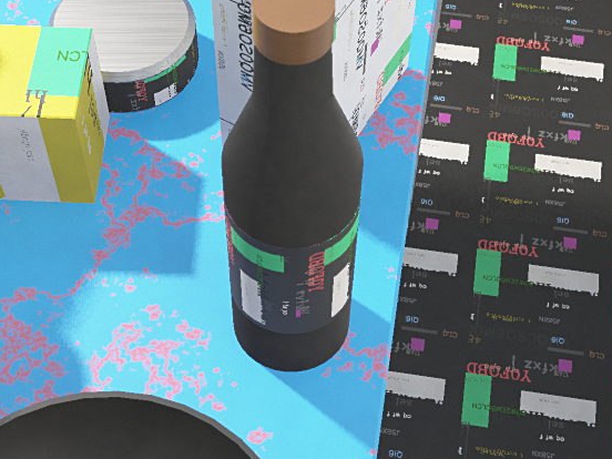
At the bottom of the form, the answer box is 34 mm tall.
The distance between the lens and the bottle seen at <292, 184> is 474 mm.
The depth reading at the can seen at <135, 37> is 675 mm.
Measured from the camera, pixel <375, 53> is 641 mm away.
